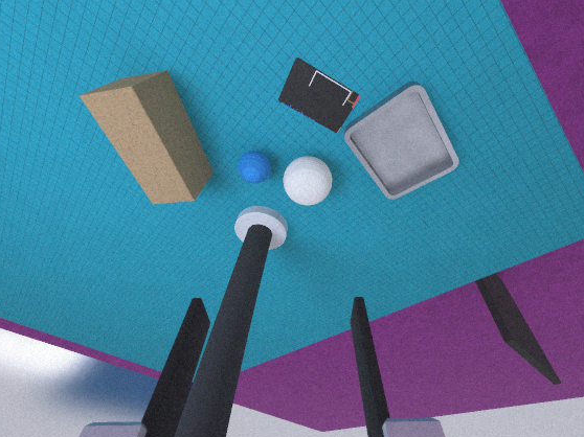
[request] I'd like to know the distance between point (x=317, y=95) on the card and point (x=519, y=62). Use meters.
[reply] 0.218 m
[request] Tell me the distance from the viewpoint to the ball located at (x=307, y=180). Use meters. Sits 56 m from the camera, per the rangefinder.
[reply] That 56 m doesn't fit this picture. I'd estimate 0.325 m.
